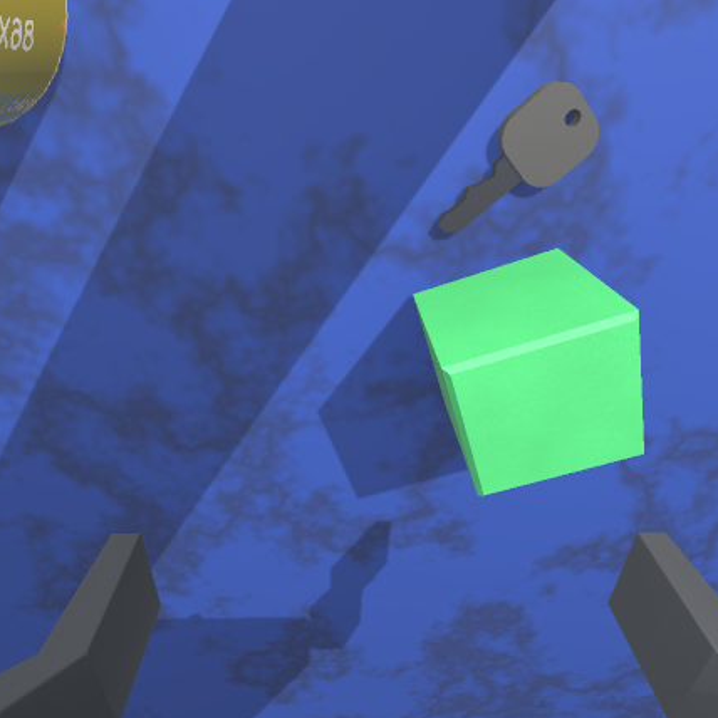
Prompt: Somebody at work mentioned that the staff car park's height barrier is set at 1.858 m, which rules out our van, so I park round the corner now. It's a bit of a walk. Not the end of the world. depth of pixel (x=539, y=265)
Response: 0.13 m

